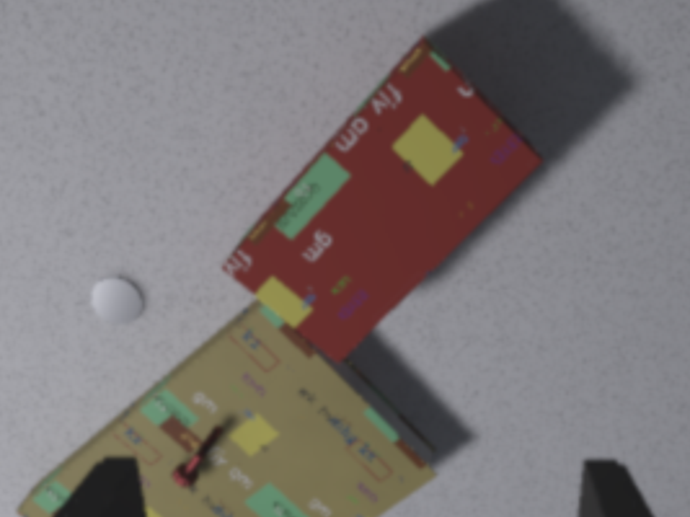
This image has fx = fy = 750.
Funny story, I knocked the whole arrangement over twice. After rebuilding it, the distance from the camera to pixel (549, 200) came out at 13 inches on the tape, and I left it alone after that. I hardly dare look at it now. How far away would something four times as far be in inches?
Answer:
52 inches.
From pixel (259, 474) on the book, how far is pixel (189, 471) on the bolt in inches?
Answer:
About 1.3 inches.
